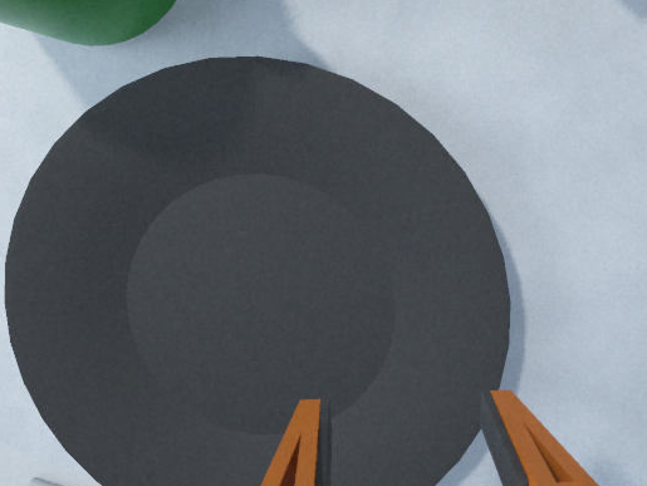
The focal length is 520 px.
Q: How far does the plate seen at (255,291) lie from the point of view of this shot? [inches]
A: About 9 in
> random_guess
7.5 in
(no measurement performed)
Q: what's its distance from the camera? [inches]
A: About 9 in
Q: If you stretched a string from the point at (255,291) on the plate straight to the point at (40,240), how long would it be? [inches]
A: About 3.5 in
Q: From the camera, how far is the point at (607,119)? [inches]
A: About 7.9 in
